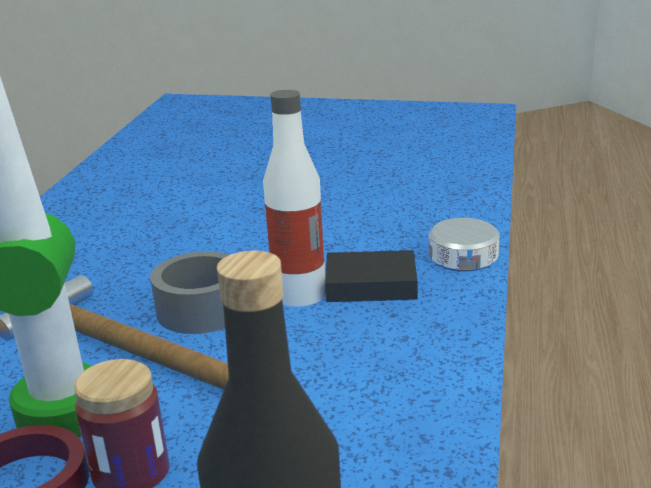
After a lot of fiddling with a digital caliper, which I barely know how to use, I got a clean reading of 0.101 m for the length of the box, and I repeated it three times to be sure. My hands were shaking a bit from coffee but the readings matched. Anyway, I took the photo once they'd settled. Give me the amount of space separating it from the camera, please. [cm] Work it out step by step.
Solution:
Real span: about 10.1 cm (as stated)
Endpoints: (326, 277), (416, 274)
Span in the image = sqrt((416 - 326)^2 + (277 - 274)^2) = 90 px
Focal length: about 900 px
Depth = focal length * real span / span in the image = 900 * 10.1 / 90 = 101.0 cm
